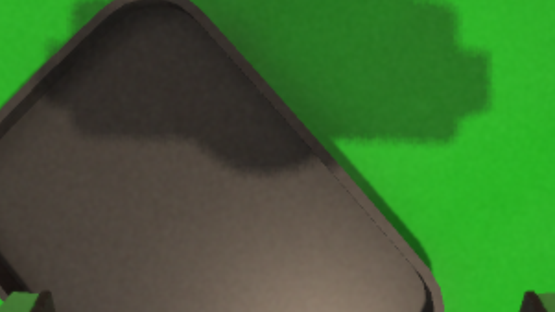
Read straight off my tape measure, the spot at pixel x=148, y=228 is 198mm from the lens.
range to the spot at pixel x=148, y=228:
198mm
